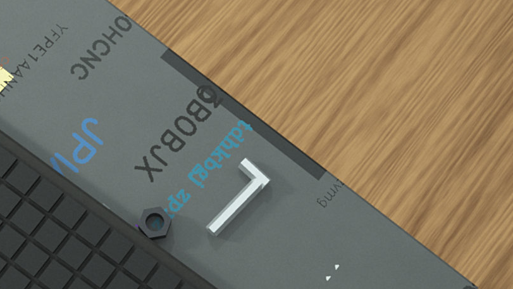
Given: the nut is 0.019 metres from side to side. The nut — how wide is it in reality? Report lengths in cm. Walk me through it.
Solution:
Actual size = 1.9 cm (given)
No estimate is needed, so the answer is 1.9 cm.
